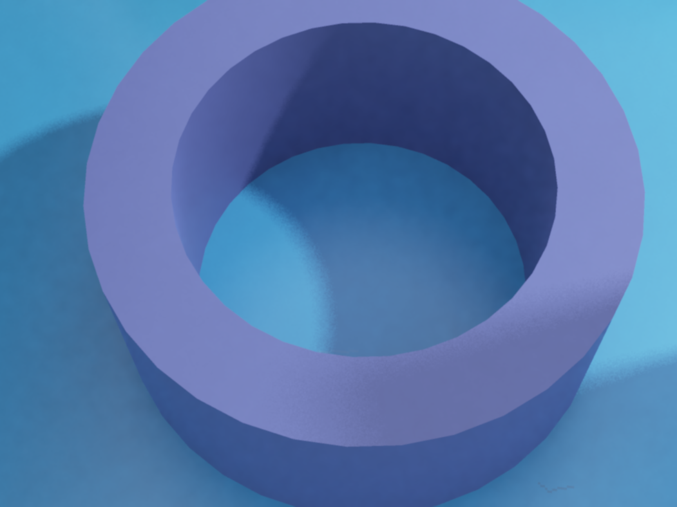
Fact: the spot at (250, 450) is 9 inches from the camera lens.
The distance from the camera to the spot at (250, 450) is 9 inches.
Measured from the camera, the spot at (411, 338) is 10.7 inches away.
